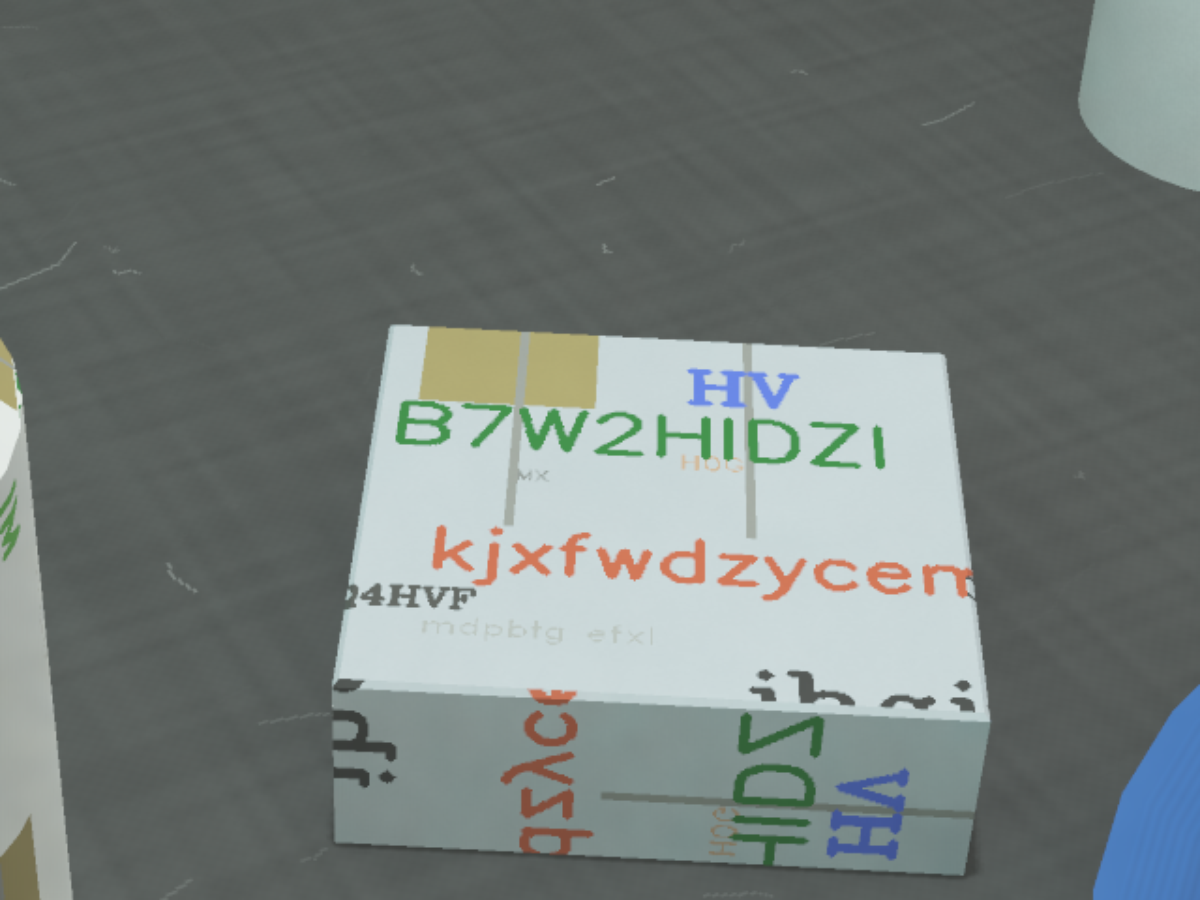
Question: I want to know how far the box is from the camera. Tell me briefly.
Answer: About 355 mm from the camera.

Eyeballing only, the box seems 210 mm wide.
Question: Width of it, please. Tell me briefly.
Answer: About 81 mm across.

